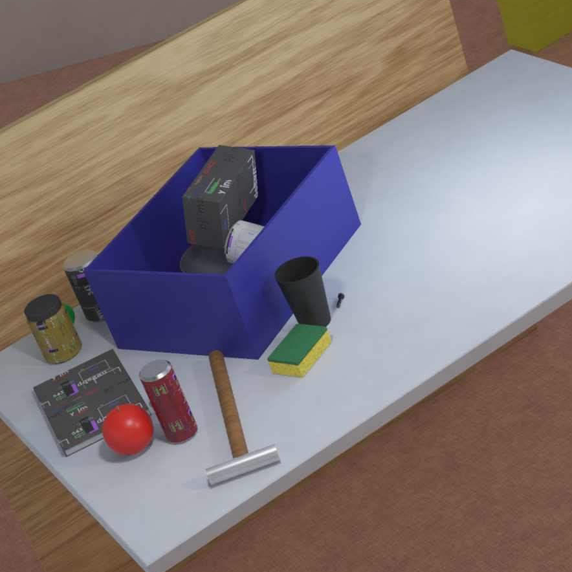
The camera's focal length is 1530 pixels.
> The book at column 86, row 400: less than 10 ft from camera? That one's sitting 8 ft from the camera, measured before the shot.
yes
